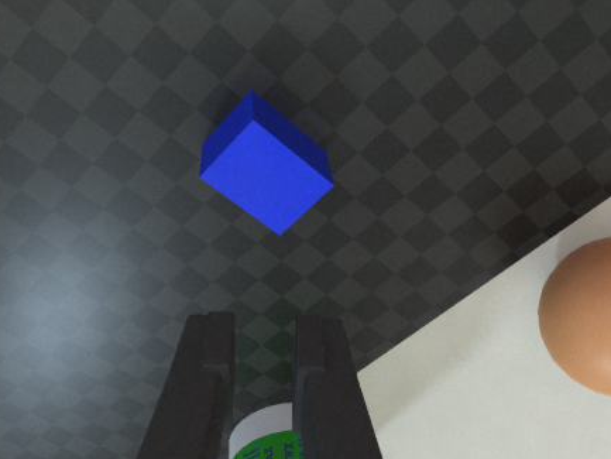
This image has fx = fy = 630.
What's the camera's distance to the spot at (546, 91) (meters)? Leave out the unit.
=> 0.205
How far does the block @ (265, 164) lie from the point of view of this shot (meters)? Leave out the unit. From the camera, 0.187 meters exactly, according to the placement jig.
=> 0.187
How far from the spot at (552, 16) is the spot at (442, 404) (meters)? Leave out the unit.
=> 0.174
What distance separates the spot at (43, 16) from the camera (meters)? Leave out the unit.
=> 0.178
